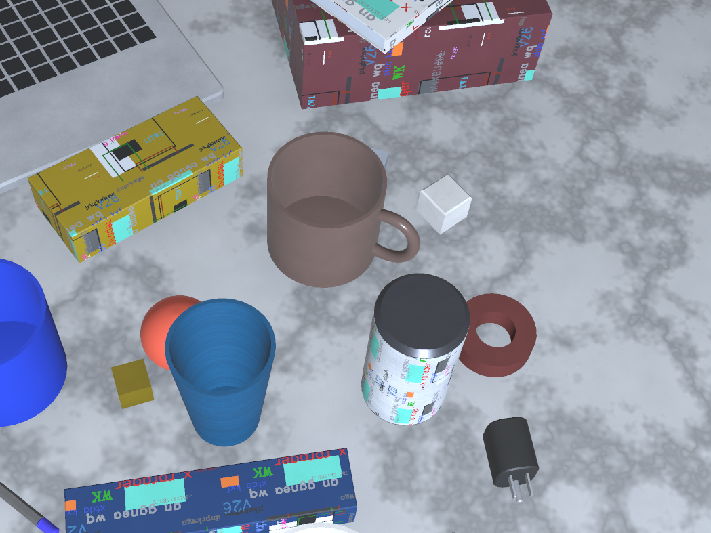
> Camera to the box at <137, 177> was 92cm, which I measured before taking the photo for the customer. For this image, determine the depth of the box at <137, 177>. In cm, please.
That's given as 92cm.
